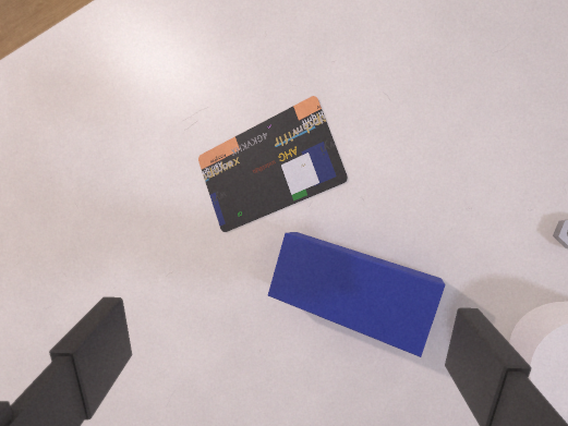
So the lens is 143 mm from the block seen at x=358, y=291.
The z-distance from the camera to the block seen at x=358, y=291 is 143 mm.
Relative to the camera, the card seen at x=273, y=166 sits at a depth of 179 mm.
